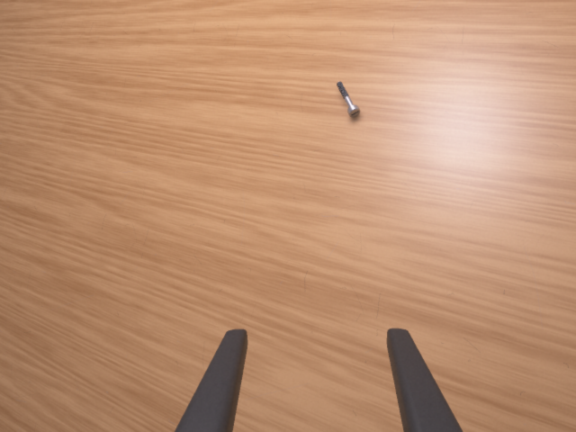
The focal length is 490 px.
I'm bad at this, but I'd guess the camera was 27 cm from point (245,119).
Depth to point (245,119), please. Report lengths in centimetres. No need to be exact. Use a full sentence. Point (245,119) has a depth from the camera of 35 cm.
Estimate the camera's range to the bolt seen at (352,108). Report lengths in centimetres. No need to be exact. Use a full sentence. The camera is separated from the bolt seen at (352,108) by 30 cm.
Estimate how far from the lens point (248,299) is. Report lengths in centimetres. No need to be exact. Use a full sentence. The distance between the lens and point (248,299) is 29 cm.
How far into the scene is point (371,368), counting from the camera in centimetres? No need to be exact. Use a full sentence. The z-distance from the camera to point (371,368) is 25 cm.
